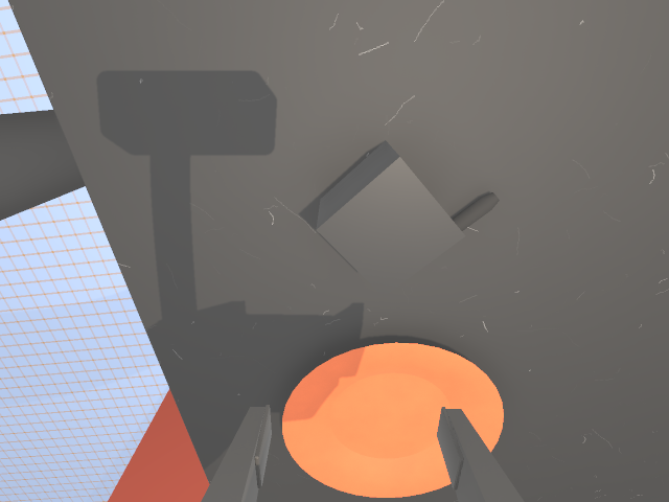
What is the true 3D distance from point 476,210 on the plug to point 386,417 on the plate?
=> Approximately 7.8in
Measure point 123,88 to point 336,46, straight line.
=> Approximately 4.9in
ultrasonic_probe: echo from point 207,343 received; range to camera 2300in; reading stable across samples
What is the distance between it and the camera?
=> About 11.2in, going by the photo. Is 2300in a typo?
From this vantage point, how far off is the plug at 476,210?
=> Approximately 8.9in
